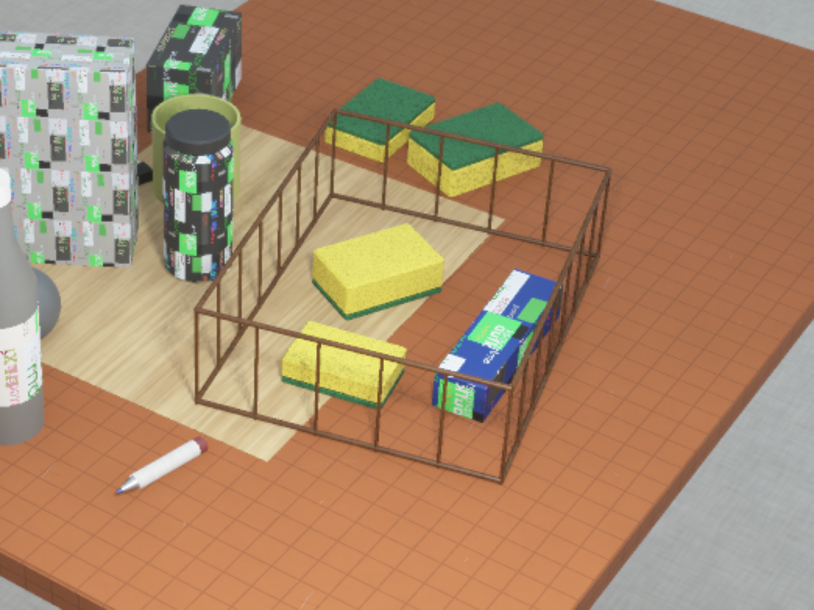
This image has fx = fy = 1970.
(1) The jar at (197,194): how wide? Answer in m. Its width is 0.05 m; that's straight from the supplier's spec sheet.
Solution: 0.05 m
